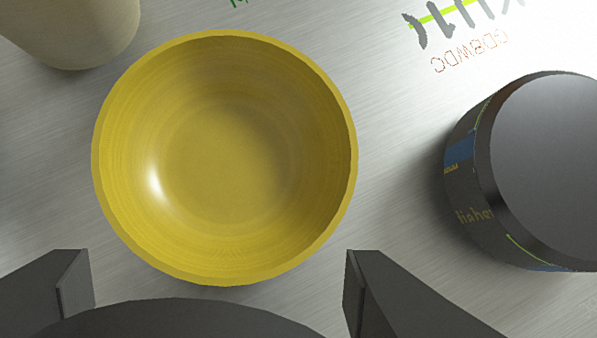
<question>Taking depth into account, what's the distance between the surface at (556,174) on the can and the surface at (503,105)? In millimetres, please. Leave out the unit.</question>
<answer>34</answer>
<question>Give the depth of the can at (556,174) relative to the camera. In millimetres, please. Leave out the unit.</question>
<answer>177</answer>
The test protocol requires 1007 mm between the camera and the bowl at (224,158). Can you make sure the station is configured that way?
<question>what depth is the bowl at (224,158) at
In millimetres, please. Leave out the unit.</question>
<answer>190</answer>
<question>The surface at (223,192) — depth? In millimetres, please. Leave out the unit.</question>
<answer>187</answer>
